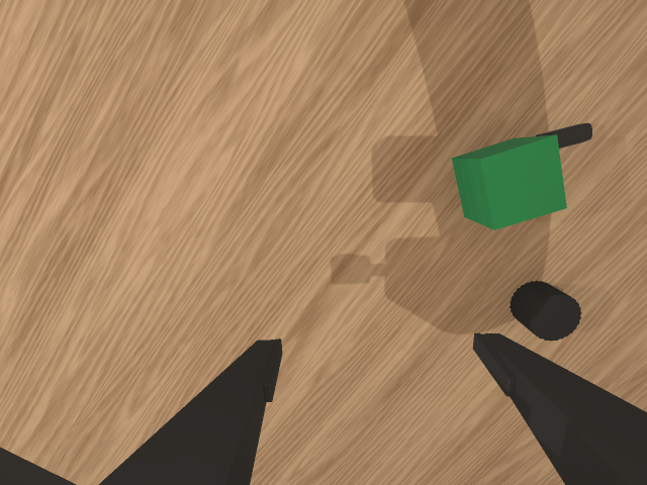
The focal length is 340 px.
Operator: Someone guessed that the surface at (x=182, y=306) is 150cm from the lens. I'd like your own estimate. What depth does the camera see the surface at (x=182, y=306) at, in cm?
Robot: 30cm.
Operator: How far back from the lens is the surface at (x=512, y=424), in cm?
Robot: Roughly 33.7cm from the viewpoint.
